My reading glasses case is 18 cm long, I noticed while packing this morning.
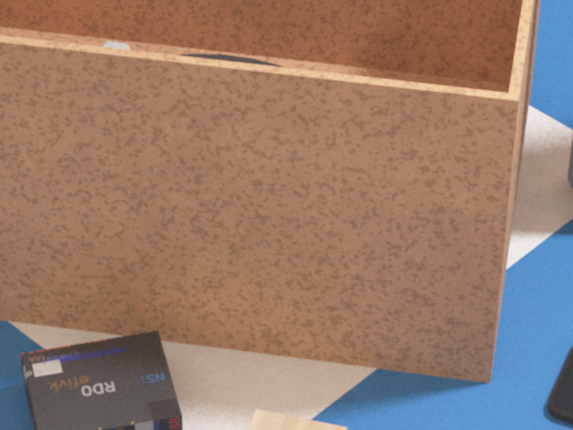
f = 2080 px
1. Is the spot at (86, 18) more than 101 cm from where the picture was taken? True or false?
true
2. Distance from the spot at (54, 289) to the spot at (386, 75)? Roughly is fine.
approx. 33 cm
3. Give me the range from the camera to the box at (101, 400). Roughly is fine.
approx. 122 cm
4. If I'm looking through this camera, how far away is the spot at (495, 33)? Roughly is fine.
approx. 146 cm
